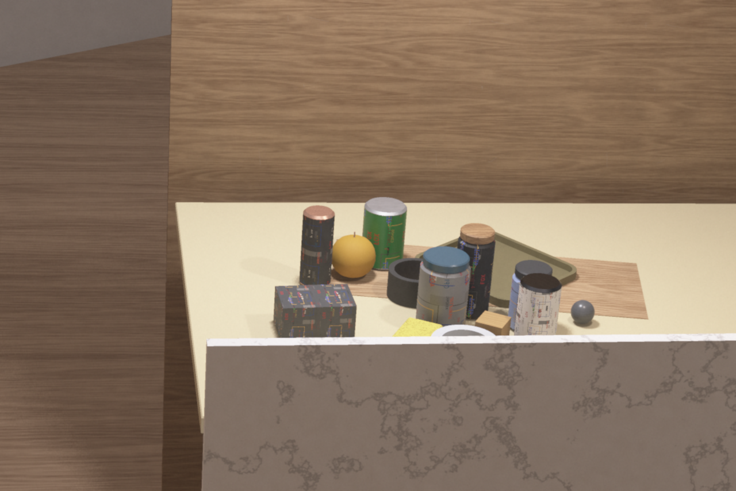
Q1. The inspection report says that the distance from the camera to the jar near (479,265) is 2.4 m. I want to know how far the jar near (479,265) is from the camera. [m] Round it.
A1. It's 2.4 m, as stated.

